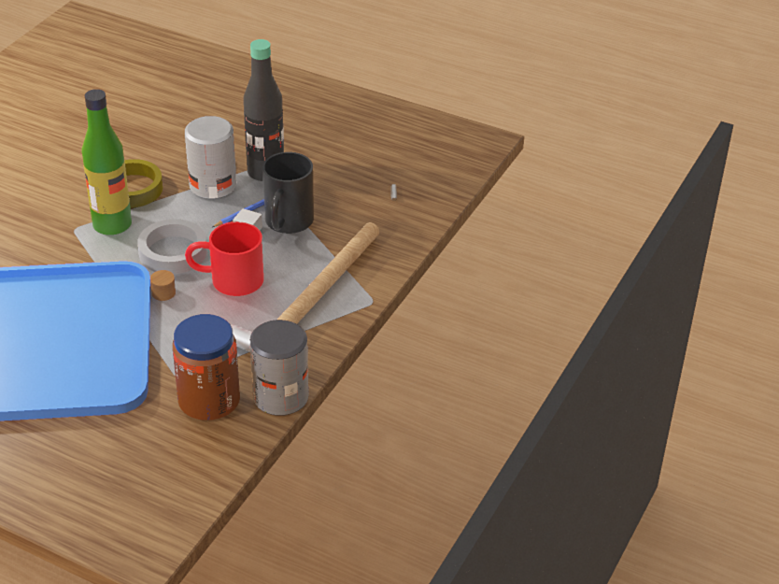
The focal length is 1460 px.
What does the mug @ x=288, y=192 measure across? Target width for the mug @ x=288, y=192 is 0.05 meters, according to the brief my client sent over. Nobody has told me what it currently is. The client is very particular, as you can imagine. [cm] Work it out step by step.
Distance ≈ 216.8 cm
Edge pixels: (263, 194), (313, 191)
Apparent span = √((313 - 263)² + (194 - 191)²) = 50 px
Actual span = distance · apparent span / focal length = 216.8 · 50 / 1460 = 7.4 cm
